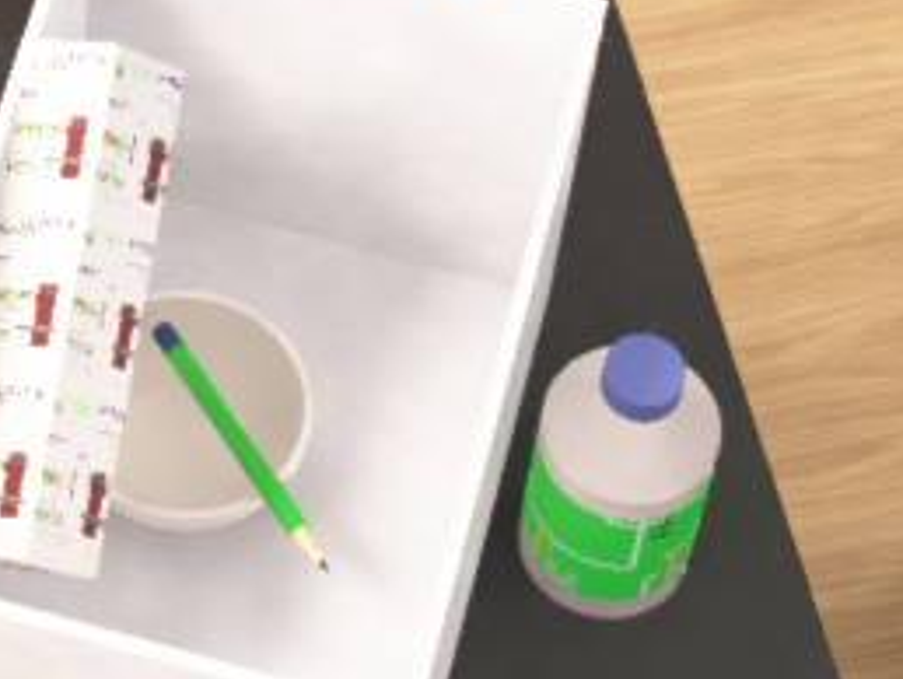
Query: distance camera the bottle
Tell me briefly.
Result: Looks like 1.8 metres.
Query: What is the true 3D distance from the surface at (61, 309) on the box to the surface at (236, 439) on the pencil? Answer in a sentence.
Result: It's about 0.17 metres.
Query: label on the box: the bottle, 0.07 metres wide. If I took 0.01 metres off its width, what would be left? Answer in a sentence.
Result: Going by the figure you gave, it's 0.06 metres.
